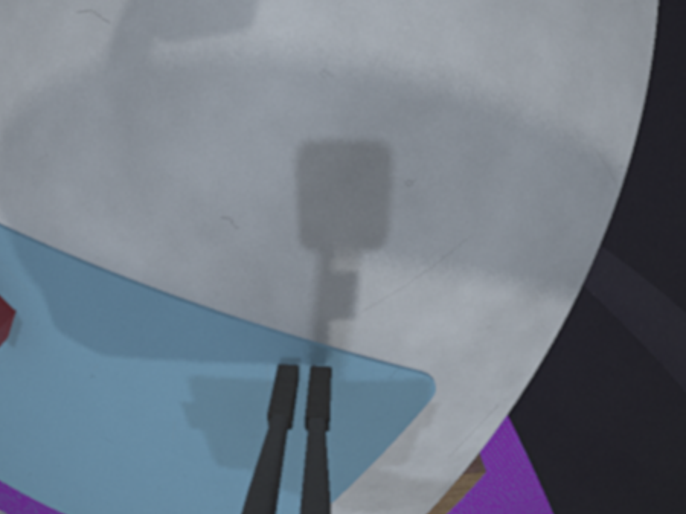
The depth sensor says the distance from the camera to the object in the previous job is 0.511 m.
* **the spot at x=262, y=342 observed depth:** 0.138 m
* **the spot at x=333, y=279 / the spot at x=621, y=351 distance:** 0.354 m
